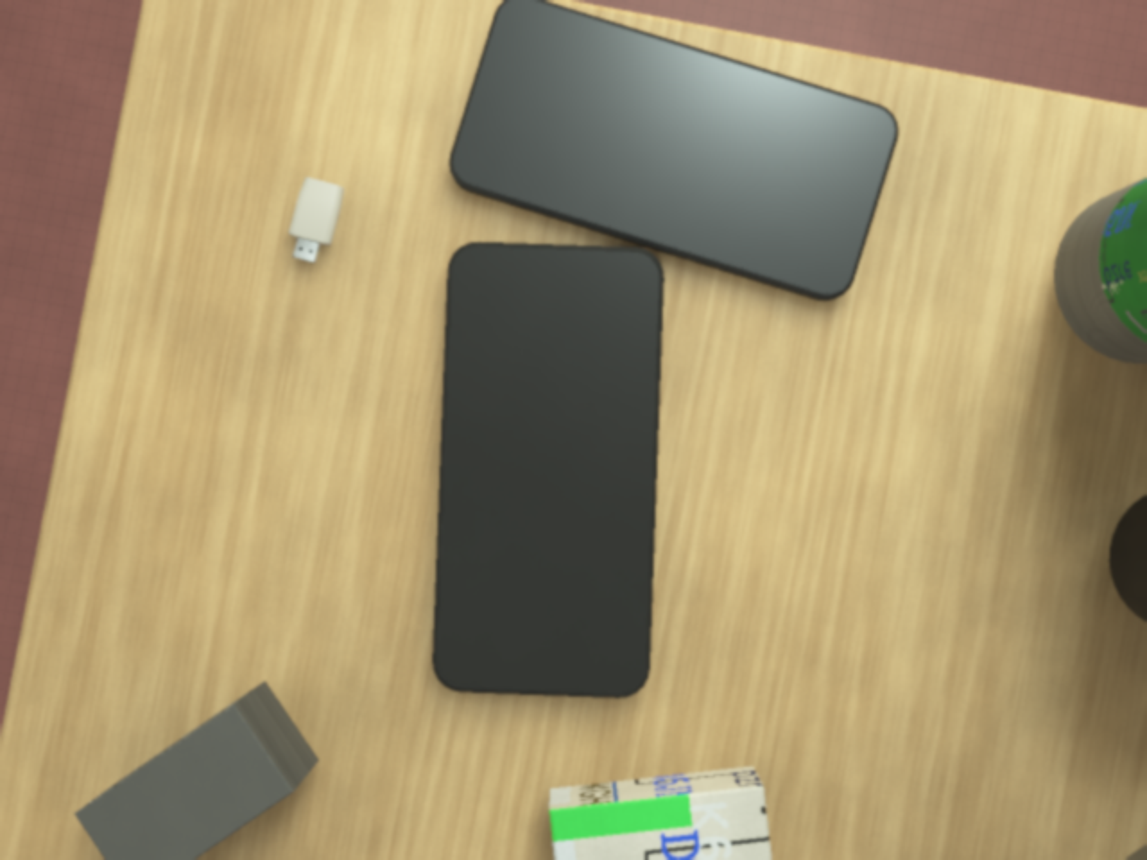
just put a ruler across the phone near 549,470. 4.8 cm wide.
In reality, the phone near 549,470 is 4.8 cm wide.
